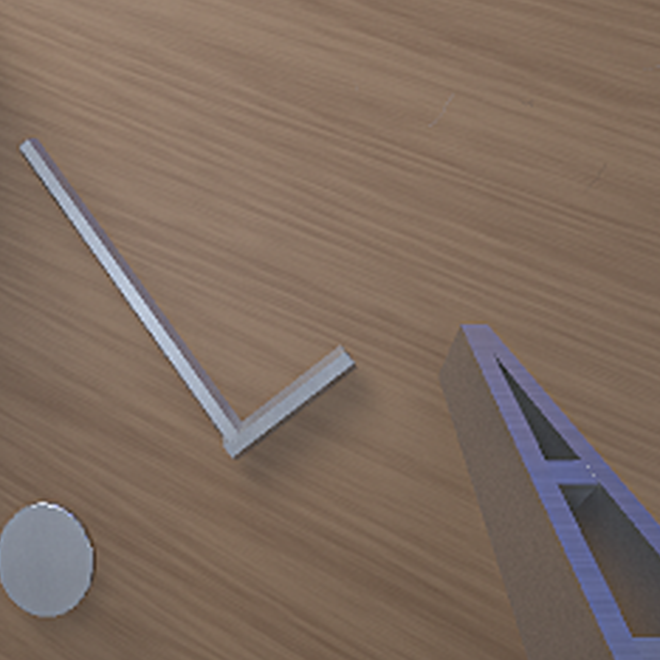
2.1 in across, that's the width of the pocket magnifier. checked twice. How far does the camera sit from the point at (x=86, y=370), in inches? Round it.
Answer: That's 6 in.
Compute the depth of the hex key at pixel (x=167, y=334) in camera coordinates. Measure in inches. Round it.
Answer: 5 in.
